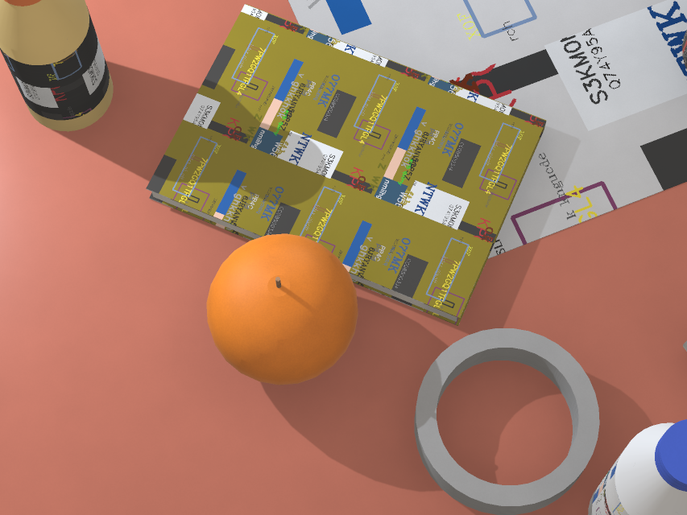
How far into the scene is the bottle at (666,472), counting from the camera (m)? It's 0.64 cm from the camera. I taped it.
0.64 cm can't be right. It looks like about 0.642m.
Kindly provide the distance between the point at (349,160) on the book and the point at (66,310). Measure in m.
0.183m
